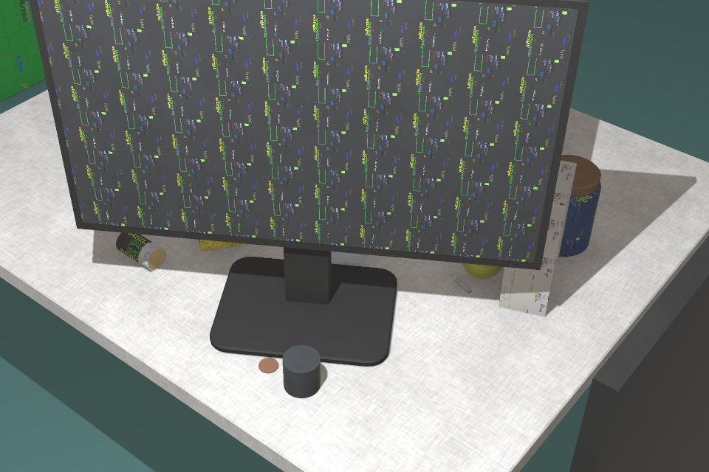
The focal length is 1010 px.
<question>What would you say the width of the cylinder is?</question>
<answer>roughly 0.042 m</answer>
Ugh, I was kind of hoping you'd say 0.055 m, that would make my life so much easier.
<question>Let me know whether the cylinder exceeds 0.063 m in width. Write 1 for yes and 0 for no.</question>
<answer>0</answer>
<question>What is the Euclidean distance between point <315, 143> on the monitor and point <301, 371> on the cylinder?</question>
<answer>roughly 0.258 m</answer>
